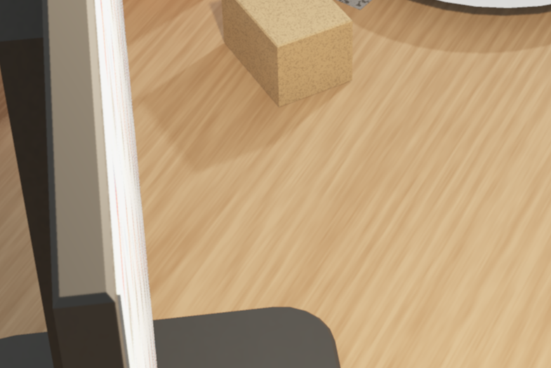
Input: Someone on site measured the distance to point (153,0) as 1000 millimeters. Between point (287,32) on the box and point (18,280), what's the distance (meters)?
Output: approx. 0.202 meters
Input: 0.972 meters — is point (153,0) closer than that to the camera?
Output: no
